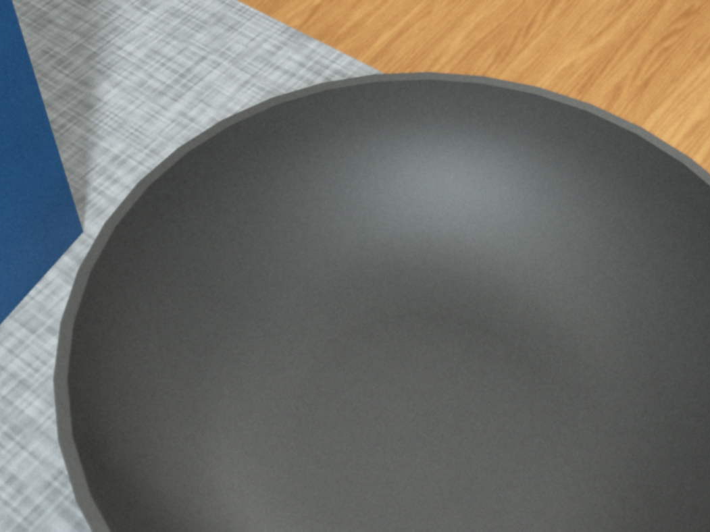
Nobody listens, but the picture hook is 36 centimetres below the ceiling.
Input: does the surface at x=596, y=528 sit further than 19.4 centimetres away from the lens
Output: Yes.
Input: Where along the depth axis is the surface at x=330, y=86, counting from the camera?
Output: The distance between the lens and the surface at x=330, y=86 is 26.9 centimetres.
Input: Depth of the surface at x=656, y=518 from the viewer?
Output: The surface at x=656, y=518 has a depth from the camera of 23.3 centimetres.
